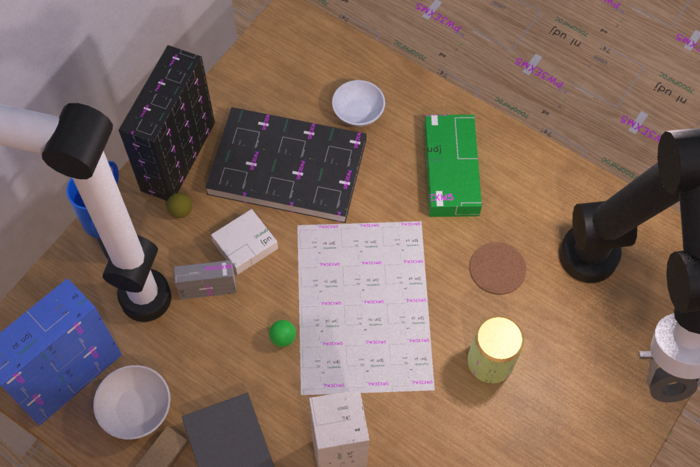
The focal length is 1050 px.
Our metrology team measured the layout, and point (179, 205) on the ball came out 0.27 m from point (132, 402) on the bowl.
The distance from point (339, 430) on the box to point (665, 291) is 0.53 m.
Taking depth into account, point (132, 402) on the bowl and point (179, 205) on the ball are 0.27 m apart.
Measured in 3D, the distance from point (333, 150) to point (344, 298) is 0.22 m.
